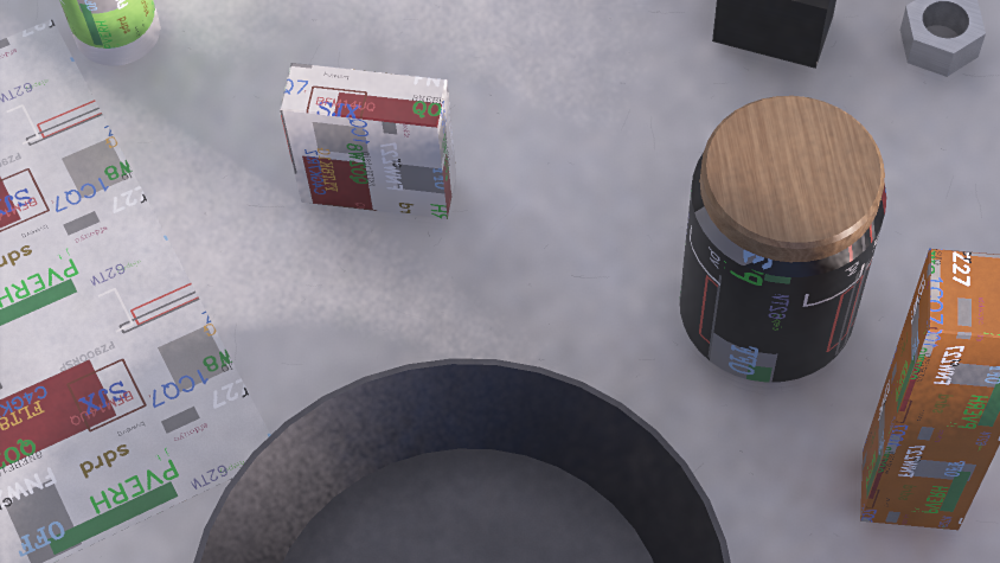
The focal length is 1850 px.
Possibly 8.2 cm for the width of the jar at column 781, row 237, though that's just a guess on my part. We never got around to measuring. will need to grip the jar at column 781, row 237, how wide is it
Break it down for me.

Depth: about 82.6 cm
Edges: (688, 213), (870, 263)
Span in the image = sqrt((870 - 688)^2 + (263 - 213)^2) = 189 px
True span = depth * span in the image / focal length = 82.6 * 189 / 1850 = 8.4 cm
